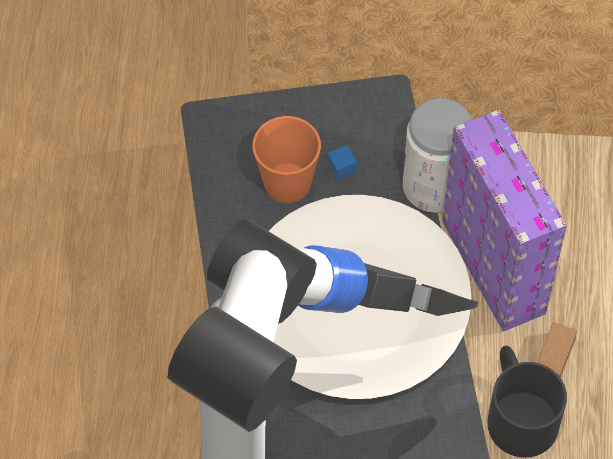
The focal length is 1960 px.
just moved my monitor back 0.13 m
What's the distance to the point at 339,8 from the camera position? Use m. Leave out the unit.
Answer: 2.61
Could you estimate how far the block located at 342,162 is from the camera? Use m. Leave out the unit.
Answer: 2.33
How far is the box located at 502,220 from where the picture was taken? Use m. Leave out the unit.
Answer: 2.09
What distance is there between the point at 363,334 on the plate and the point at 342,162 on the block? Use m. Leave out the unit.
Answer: 0.22
